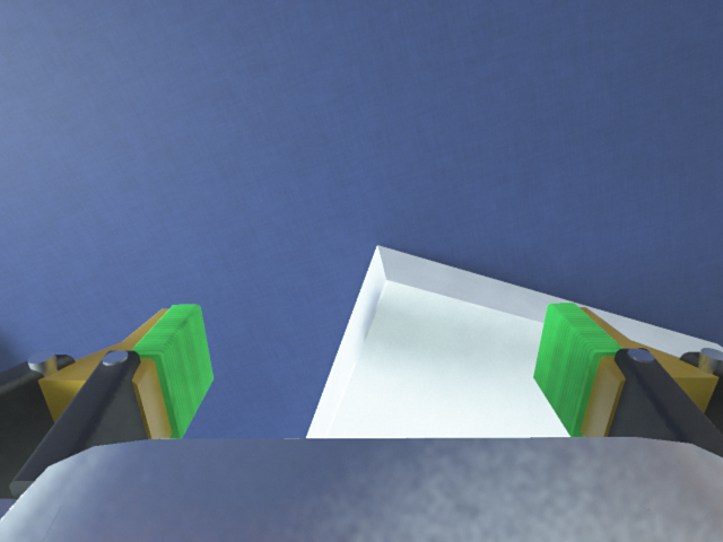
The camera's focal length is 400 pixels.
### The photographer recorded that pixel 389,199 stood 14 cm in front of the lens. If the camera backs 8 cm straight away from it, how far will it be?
22 cm.

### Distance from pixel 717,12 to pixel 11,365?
27.7 cm.

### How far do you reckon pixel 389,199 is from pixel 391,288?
3.6 cm.

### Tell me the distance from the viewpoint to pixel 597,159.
13.8 cm.

